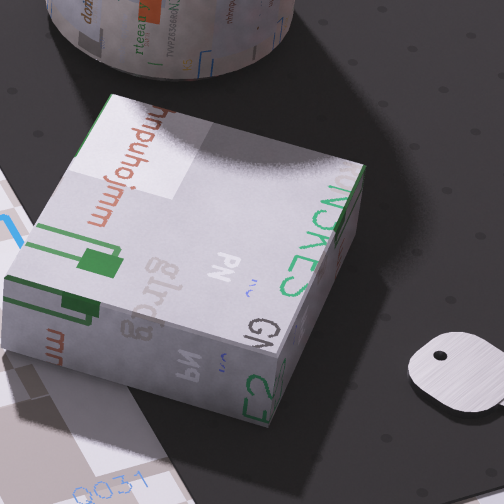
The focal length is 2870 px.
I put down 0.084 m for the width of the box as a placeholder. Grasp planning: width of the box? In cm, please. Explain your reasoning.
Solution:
Depth ≈ 79.2 cm
Edge pixels: (41, 214), (326, 299)
Size in the image = √((326 - 41)² + (299 - 214)²) = 297 px
Physical size = depth · size in the image / focal length = 79.2 · 297 / 2870 = 8.2 cm
